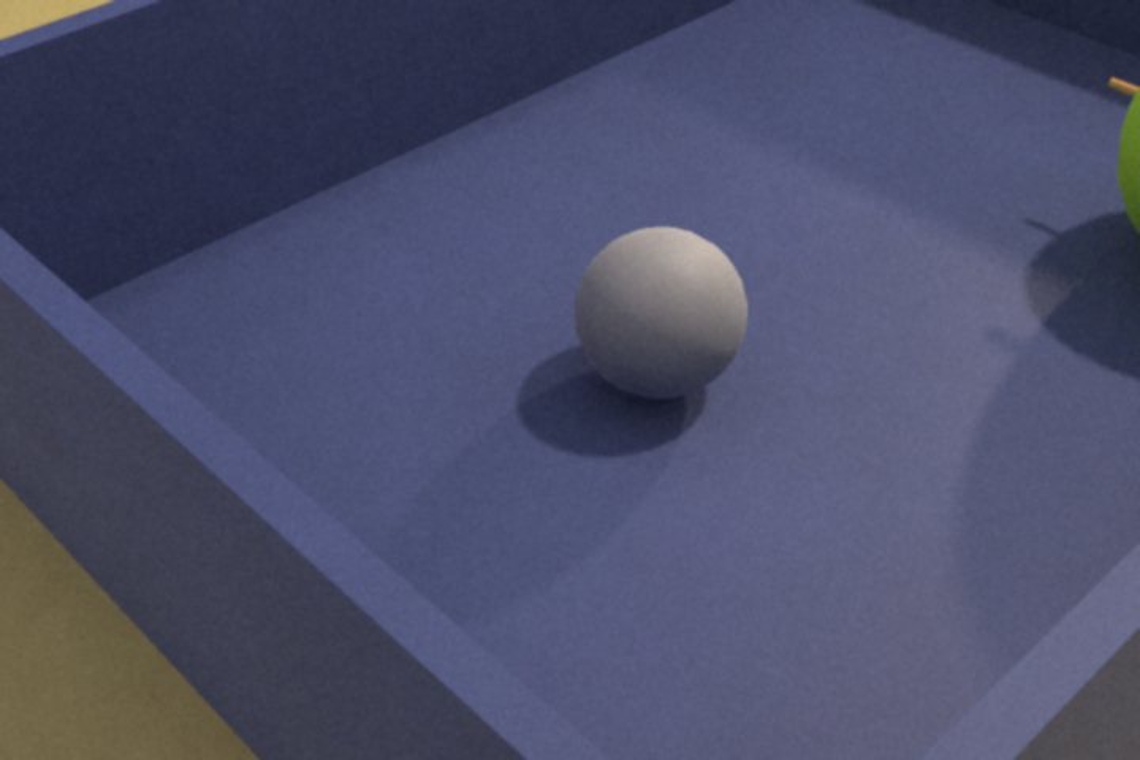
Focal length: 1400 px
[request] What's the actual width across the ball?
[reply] 3.8cm.
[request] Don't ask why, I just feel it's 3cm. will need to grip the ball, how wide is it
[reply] 3.8cm.
